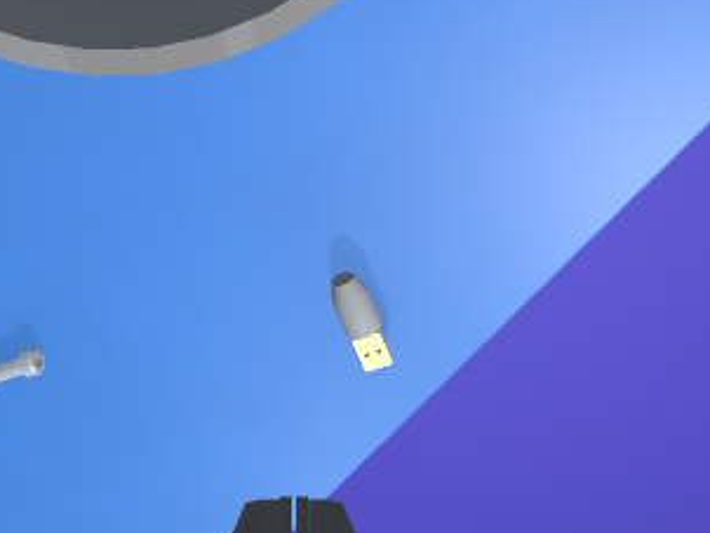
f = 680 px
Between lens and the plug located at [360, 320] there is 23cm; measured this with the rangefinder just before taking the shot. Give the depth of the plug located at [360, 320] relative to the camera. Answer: 23cm
